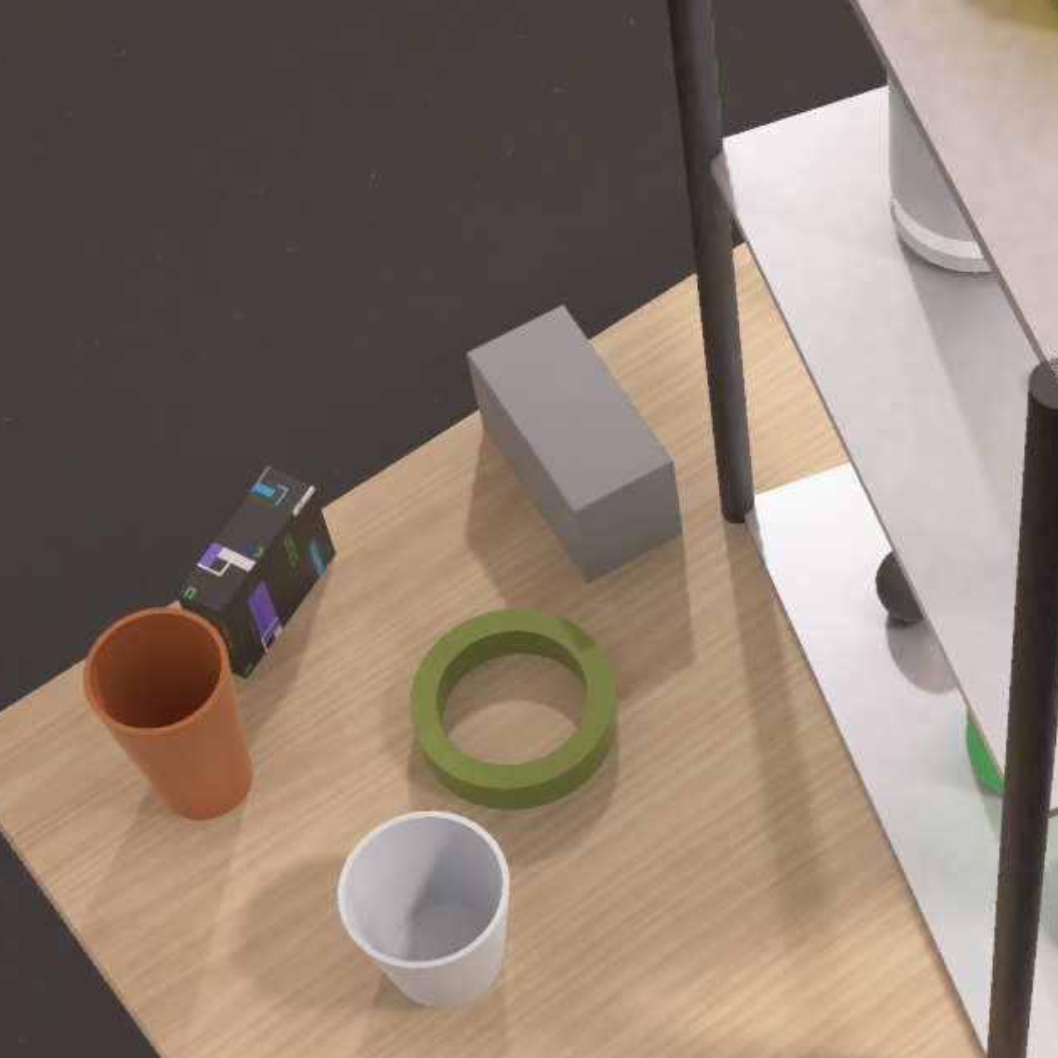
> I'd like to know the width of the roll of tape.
10 cm
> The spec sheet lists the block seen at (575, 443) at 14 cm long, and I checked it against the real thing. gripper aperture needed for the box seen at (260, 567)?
9 cm
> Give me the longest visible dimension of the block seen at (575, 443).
14 cm
